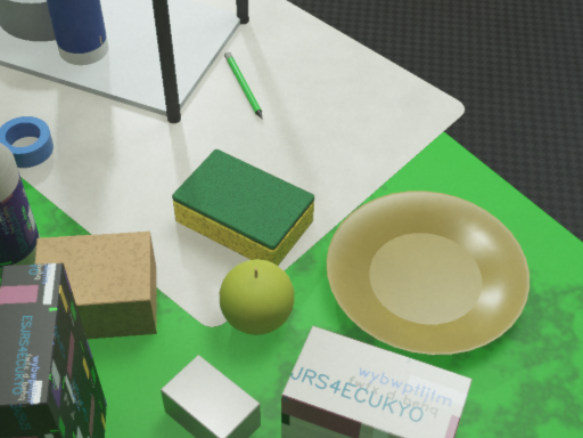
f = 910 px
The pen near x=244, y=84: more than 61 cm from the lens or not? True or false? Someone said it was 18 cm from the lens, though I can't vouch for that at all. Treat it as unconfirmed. true
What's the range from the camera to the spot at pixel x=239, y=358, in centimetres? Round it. 72 cm
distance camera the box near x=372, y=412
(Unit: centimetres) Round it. 60 cm
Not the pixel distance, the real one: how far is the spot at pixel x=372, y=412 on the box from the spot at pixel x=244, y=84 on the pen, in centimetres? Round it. 41 cm
